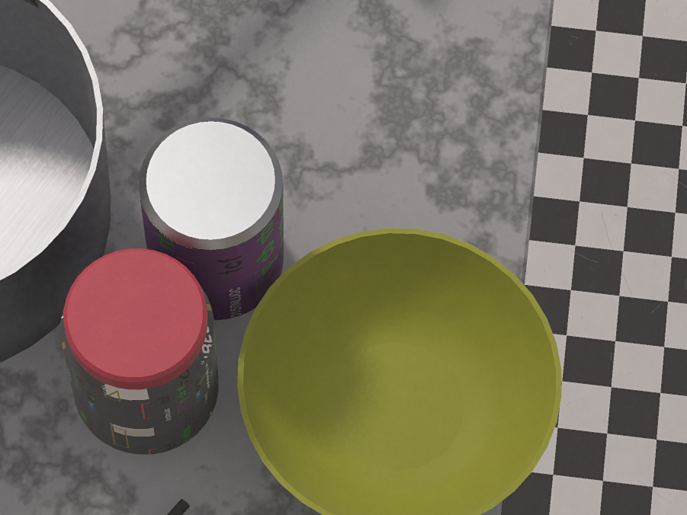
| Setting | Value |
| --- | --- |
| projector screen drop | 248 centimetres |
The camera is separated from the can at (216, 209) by 139 centimetres.
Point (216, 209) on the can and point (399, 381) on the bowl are 15 centimetres apart.
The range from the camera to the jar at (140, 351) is 136 centimetres.
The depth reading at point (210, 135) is 141 centimetres.
